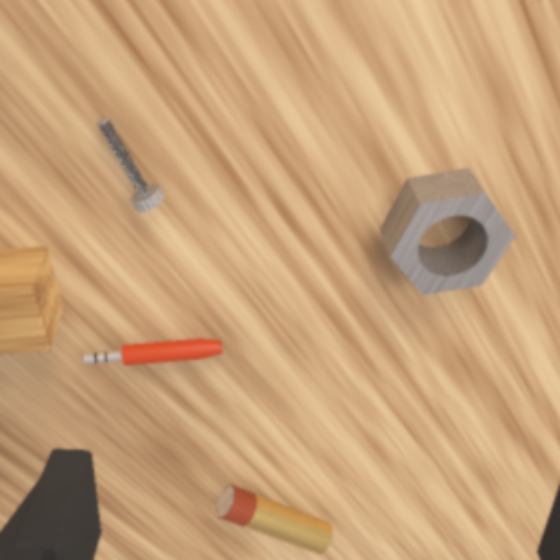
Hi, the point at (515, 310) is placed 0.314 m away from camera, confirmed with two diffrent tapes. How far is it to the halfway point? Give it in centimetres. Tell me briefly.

Going by the figure you gave, it's 15.7 centimeters.

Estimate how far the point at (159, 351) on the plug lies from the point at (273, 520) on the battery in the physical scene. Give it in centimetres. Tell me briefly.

12.1 centimeters

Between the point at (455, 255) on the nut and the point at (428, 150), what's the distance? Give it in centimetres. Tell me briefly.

4.5 centimeters

